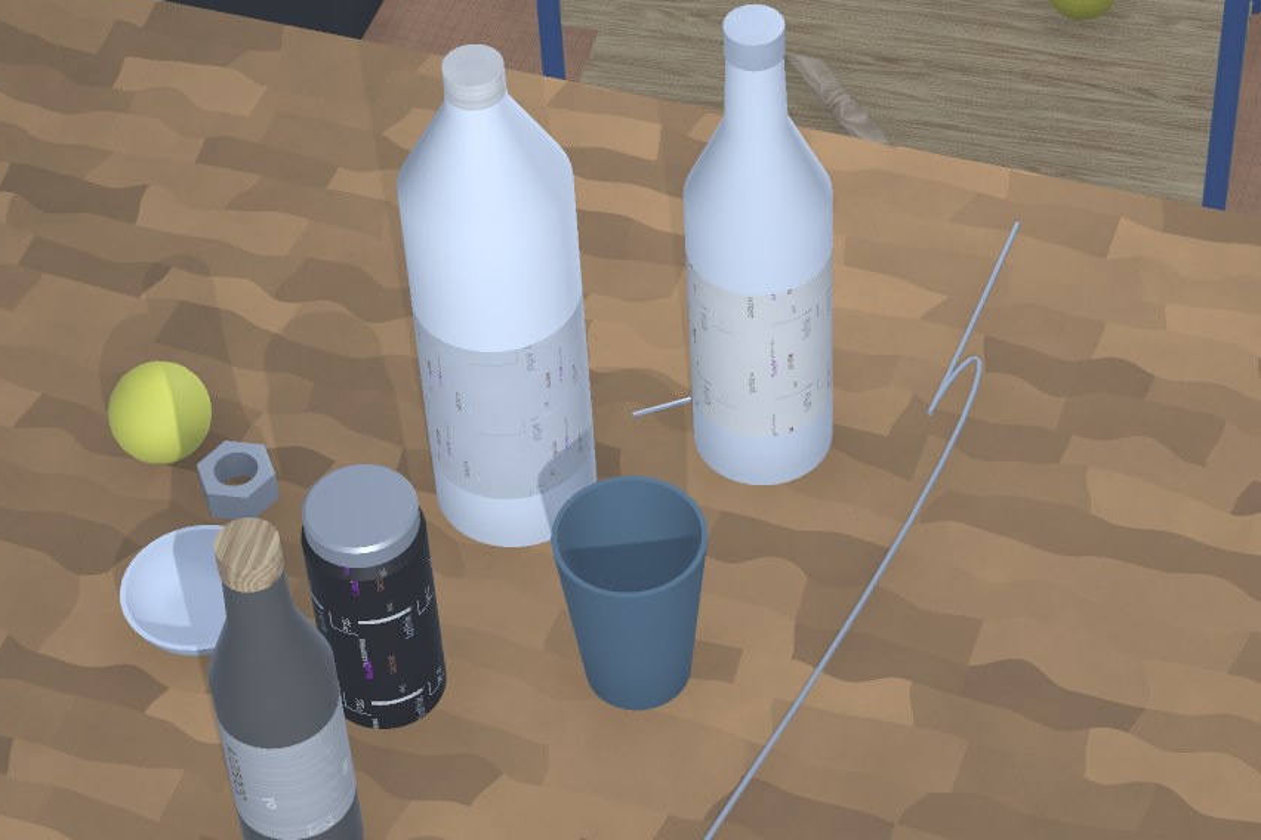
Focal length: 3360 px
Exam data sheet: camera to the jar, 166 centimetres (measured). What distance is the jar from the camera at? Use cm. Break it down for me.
Distance = 166.0 cm (from the question)
Answer: 166.0 cm
